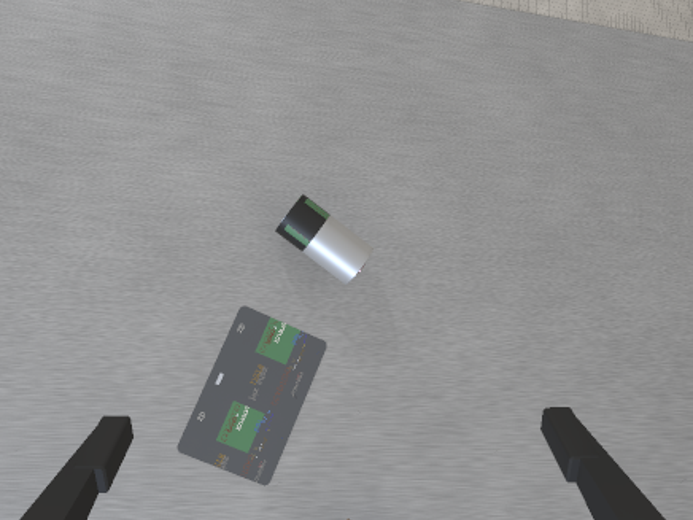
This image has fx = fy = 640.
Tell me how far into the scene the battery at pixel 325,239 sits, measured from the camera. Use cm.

34.9 cm.

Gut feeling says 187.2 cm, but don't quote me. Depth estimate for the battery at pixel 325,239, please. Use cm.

34.9 cm.

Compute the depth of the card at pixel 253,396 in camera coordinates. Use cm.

35.1 cm.

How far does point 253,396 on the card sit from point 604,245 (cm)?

24.5 cm.

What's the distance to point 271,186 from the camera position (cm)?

37.3 cm.

